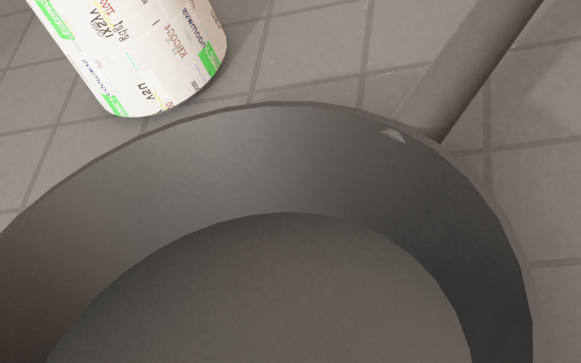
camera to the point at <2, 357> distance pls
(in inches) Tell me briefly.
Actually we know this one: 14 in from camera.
I'll go with the given 14 in.
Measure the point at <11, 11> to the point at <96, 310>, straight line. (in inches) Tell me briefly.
11.6 in
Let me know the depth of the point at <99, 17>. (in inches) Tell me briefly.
The depth is 15.8 in.
